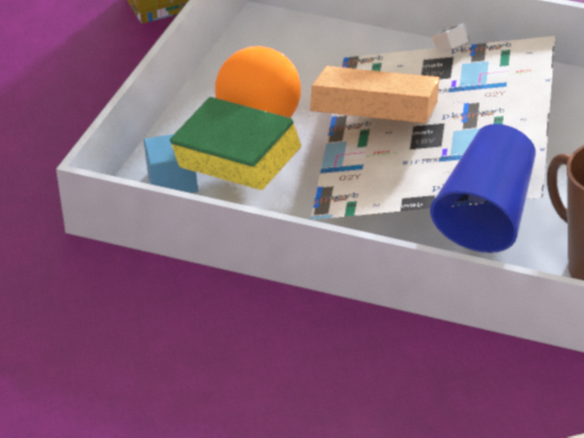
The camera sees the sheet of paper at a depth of 9 feet.
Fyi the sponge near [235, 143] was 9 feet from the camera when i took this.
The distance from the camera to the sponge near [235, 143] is 9 feet.
